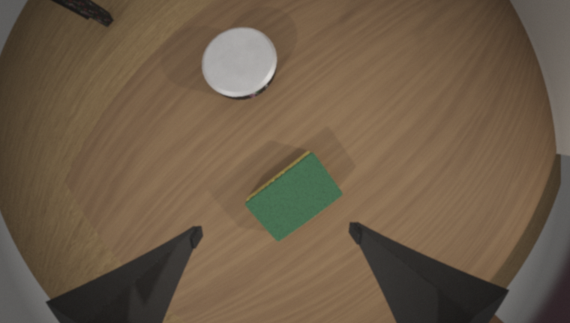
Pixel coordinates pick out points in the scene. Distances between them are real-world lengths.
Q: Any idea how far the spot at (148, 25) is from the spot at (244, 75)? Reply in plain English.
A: 147.2 cm
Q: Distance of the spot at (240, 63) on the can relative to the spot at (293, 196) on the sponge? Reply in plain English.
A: My estimate is 16 cm.
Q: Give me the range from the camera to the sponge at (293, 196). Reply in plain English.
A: Looks like 24 cm.
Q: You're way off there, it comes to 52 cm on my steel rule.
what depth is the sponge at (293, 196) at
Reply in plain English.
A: 52 cm from the camera.
